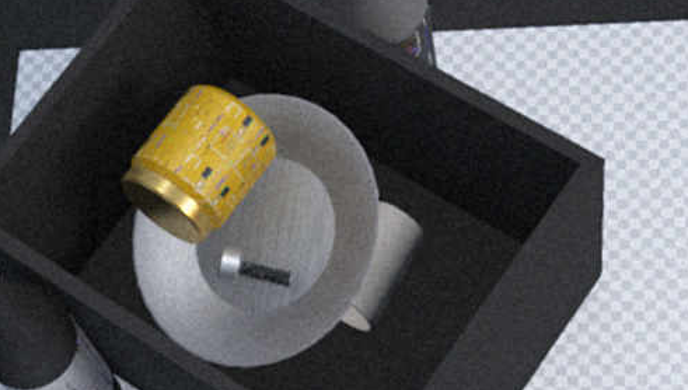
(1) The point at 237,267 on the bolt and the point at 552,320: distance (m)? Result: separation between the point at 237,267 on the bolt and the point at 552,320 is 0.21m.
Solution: 0.21
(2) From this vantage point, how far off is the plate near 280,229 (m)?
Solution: 1.14
